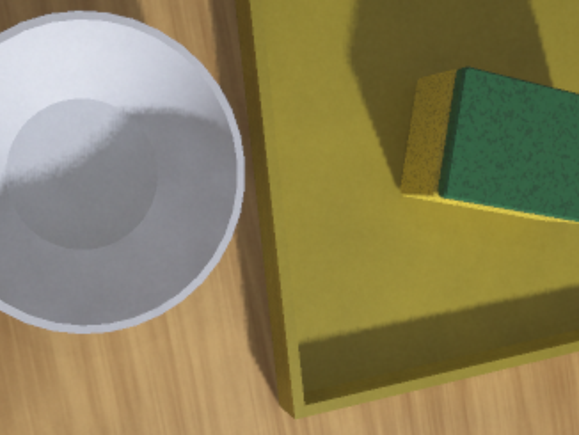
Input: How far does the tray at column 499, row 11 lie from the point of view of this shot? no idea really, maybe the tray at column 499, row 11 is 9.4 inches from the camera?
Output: 12.9 inches
